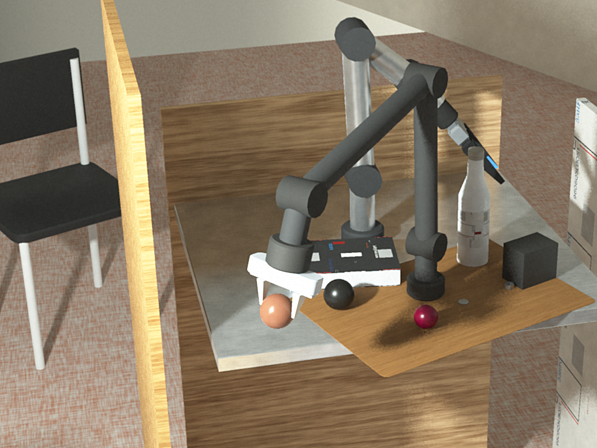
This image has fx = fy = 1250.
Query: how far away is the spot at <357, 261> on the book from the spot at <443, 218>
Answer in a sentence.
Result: Taking depth into account, the spot at <357, 261> on the book and the spot at <443, 218> are 32 centimeters apart.
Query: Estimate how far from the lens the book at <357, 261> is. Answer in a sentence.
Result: The book at <357, 261> is at a depth of 237 centimeters.
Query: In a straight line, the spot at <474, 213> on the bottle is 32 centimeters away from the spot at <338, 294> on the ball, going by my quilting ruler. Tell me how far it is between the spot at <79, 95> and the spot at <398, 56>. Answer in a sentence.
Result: As the crow flies, the spot at <79, 95> to the spot at <398, 56> is 186 centimeters.
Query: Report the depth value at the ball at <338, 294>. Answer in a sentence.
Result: The depth at the ball at <338, 294> is 221 centimeters.
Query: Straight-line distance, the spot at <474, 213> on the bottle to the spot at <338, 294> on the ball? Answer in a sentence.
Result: The distance from the spot at <474, 213> on the bottle to the spot at <338, 294> on the ball is 32 centimeters.
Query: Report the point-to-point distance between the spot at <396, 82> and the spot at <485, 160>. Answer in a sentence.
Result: The vector from the spot at <396, 82> to the spot at <485, 160> has a length of 23 centimeters.
